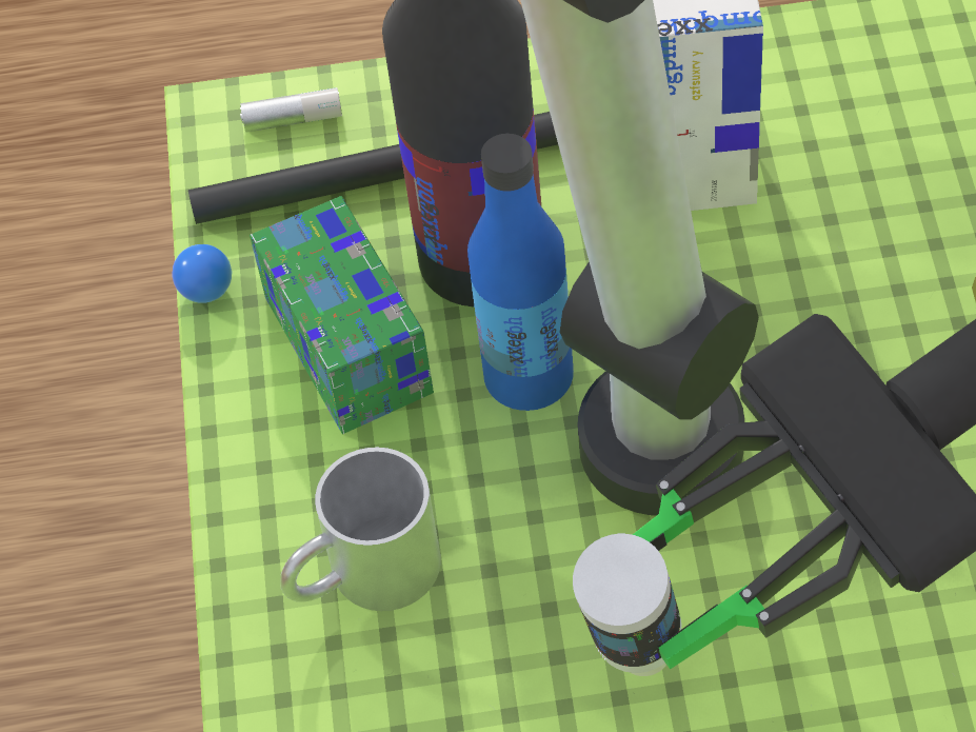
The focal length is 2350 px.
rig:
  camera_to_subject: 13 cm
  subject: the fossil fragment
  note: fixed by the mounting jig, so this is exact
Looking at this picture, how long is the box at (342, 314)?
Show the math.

Depth ≈ 154.6 cm
Edge pixels: (290, 218), (397, 409)
Apparent size = sqrt((397 - 290)^2 + (409 - 218)^2) = 219 px
Real size = depth * apparent size / focal length = 154.6 * 219 / 2350 = 14.4 cm
